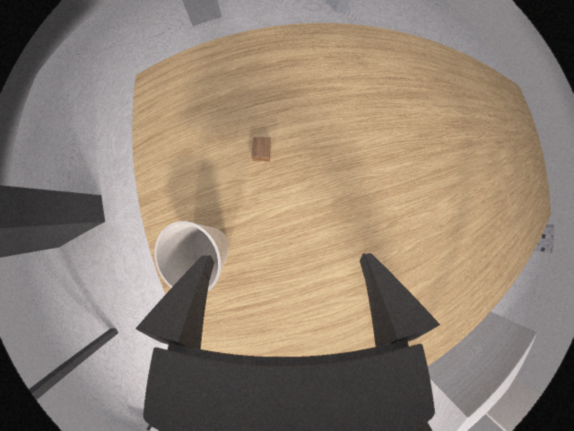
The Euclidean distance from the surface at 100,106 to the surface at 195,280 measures 183 cm.
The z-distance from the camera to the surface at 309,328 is 28 cm.
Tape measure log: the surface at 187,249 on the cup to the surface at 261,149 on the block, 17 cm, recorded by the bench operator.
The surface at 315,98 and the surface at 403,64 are 25.7 cm apart.
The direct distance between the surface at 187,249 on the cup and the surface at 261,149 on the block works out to 17 cm.
